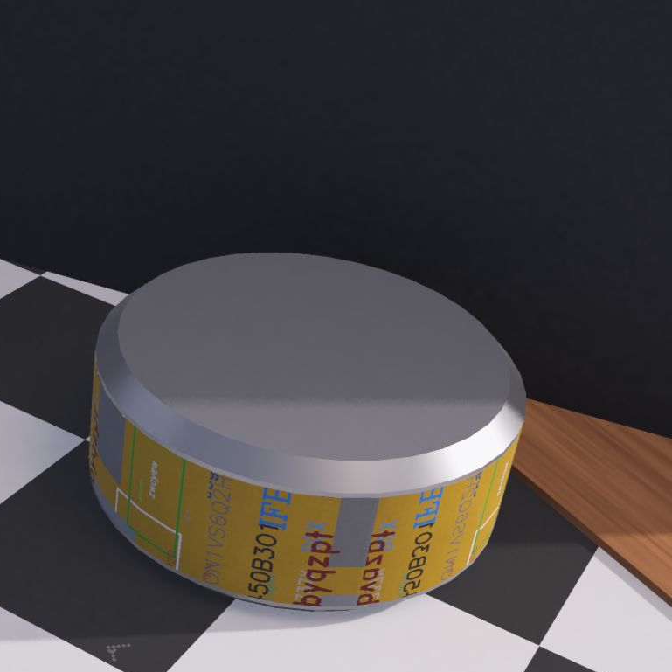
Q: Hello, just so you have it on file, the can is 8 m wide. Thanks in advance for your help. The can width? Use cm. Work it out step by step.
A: 8 m can't be right, so I'll go by the picture.
Depth ≈ 24.9 cm
Edges: (93, 390), (509, 473)
Size in pixels = sqrt((509 - 93)^2 + (473 - 390)^2) = 424 px
Focal length ≈ 1320 px
True size = depth * size in pixels / focal length = 24.9 * 424 / 1320 = 8.0 cm
